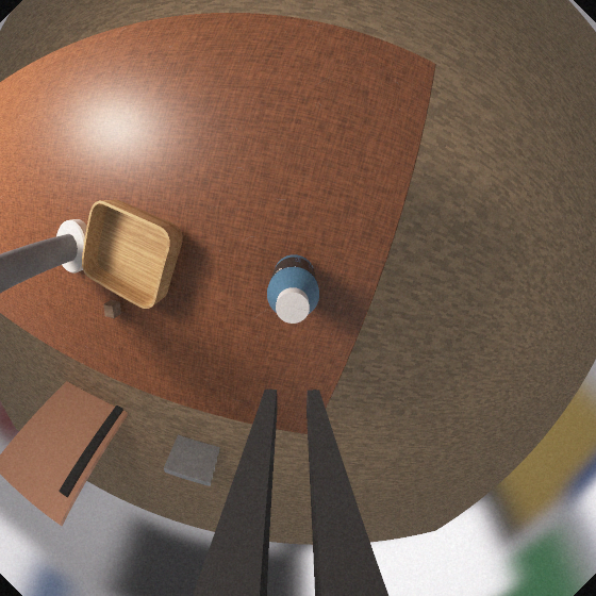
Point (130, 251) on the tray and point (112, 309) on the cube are 10 centimetres apart.
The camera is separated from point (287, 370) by 38 centimetres.
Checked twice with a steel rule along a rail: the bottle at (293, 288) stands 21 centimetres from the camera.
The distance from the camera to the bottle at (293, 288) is 21 centimetres.
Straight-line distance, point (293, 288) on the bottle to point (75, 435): 203 centimetres.
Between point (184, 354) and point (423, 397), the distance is 155 centimetres.
